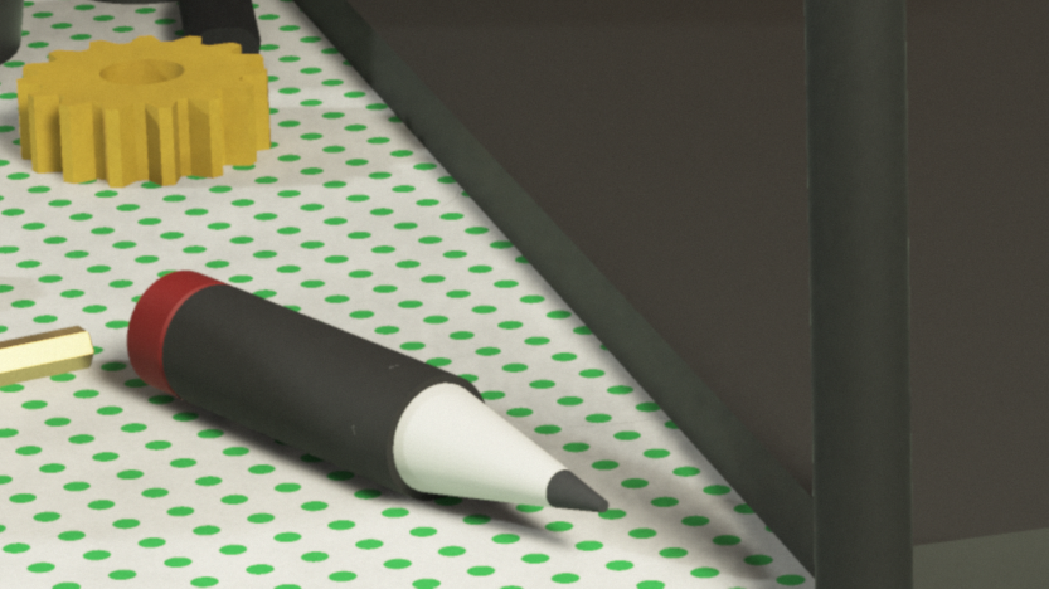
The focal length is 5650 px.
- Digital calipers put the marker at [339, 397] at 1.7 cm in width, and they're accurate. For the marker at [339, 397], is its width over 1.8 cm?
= nope
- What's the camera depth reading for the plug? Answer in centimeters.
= 93.7
